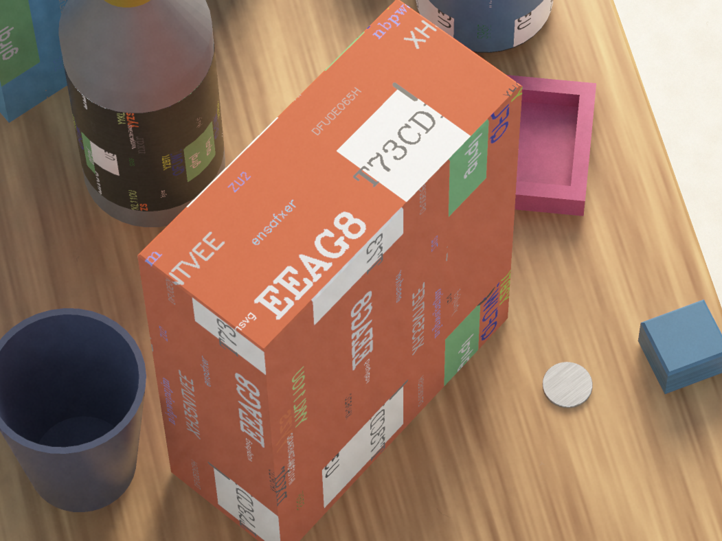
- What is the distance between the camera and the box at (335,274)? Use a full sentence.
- The camera is separated from the box at (335,274) by 118.3 cm.
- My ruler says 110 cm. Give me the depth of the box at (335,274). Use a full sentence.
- The box at (335,274) sits 110 cm from the camera.
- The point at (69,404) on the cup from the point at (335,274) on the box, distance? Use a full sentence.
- The 3D distance between the point at (69,404) on the cup and the point at (335,274) on the box comes to 20.7 cm.
